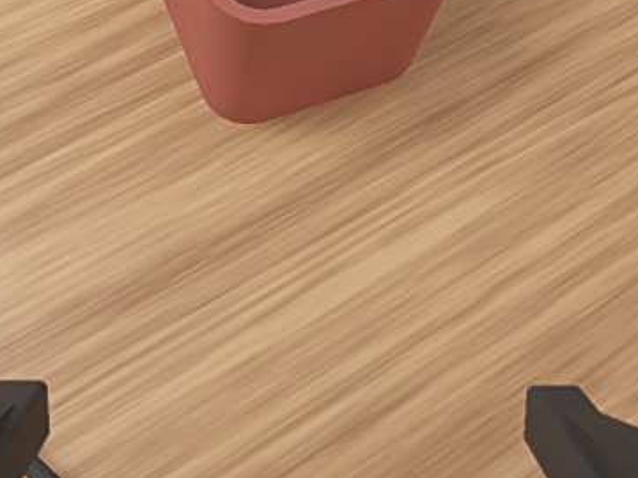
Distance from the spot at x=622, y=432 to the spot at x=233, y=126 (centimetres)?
About 16.6 cm.
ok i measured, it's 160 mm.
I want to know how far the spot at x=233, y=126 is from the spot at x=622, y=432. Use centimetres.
16 cm.
